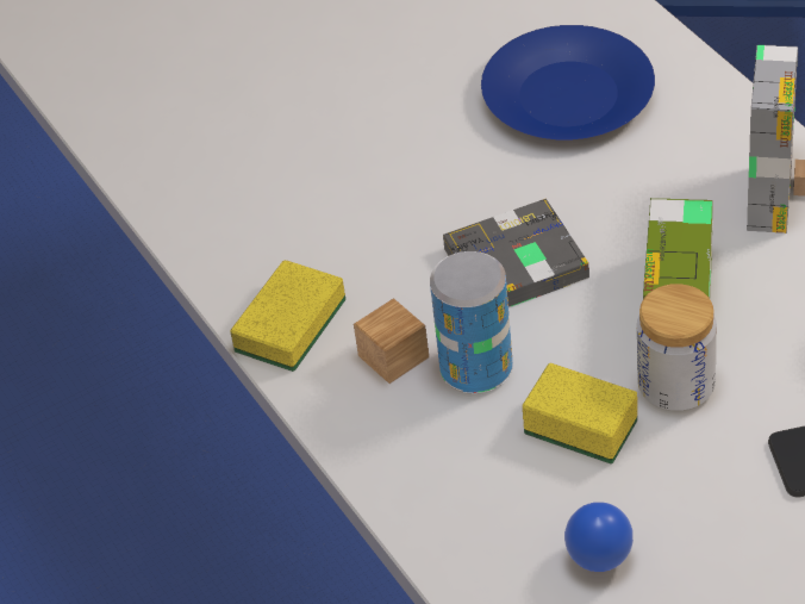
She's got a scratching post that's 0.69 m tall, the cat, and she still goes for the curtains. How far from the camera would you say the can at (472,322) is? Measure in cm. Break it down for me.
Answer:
Actual size ≈ 6.5 cm
Edges: (434, 325), (509, 319)
Apparent size = √((509 - 434)² + (325 - 319)²) = 75 px
Focal length ≈ 2120 px
Depth = focal length × actual size / apparent size = 2120 × 6.5 / 75 = 183.7 cm
